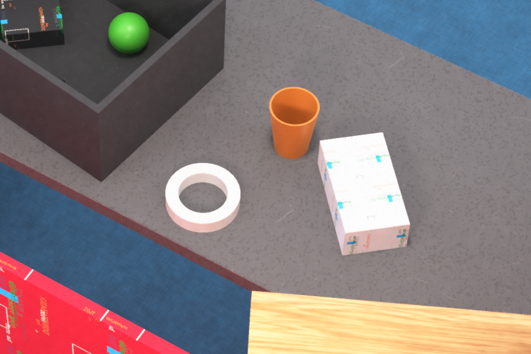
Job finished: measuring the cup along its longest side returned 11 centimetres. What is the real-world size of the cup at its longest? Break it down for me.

True size = 11.0 cm (given)
No estimate is needed, so the answer is 11.0 cm.
